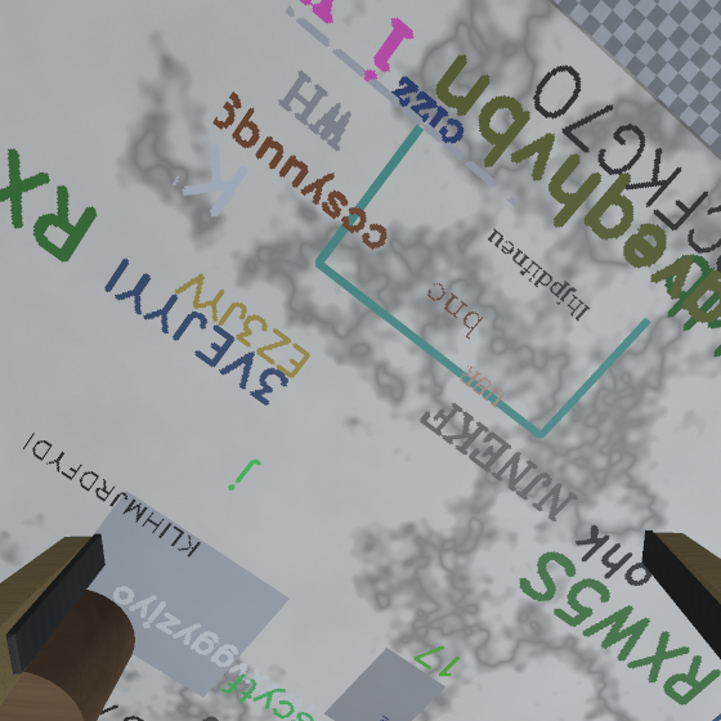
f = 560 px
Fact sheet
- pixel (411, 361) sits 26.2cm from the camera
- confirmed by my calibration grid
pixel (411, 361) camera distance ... 26.2cm
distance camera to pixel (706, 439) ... 27cm
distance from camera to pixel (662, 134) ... 23.5cm
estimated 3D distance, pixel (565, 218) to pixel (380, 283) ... 8.5cm
